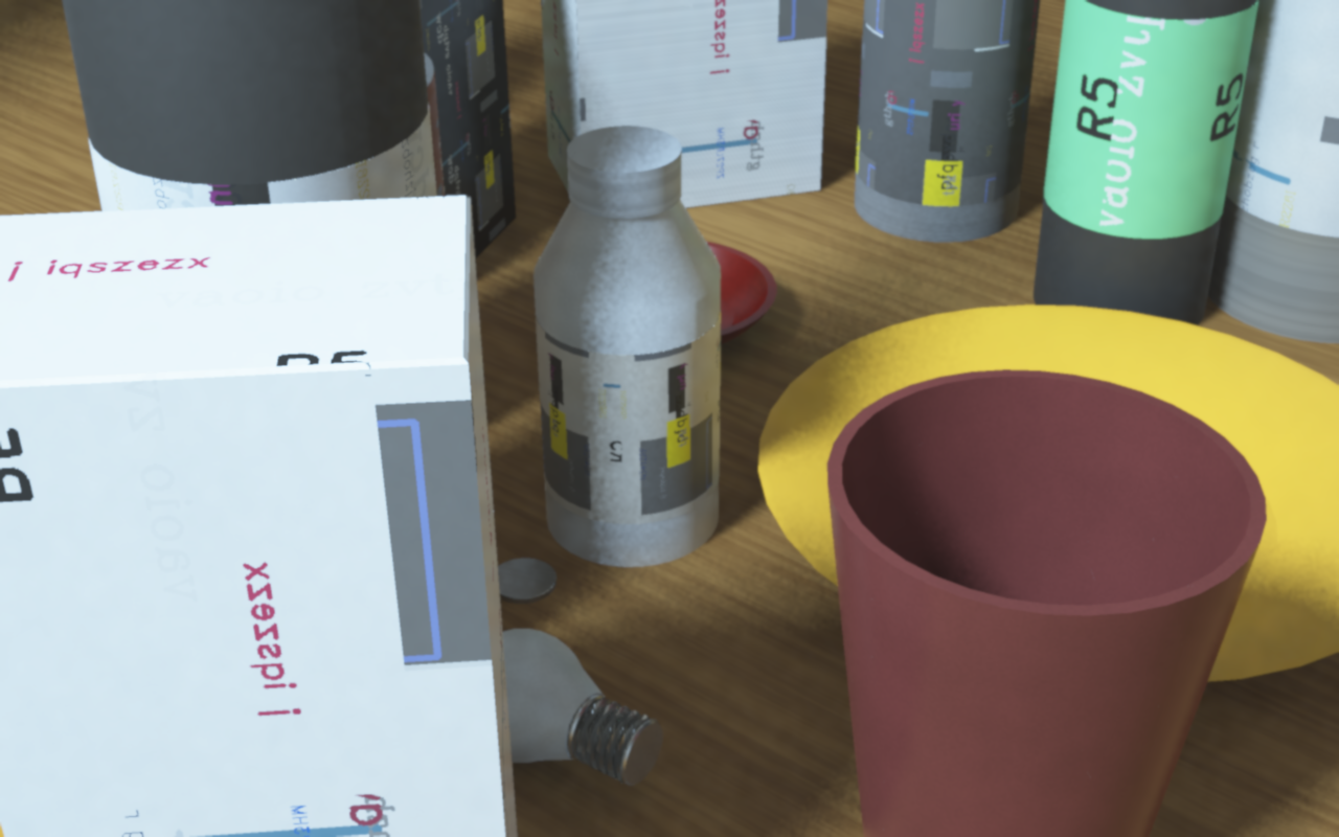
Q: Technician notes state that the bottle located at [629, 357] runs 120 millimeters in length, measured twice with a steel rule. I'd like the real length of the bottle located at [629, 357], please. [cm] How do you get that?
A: Real size = 12.0 cm (your figure)
So the length is 12.0 cm.
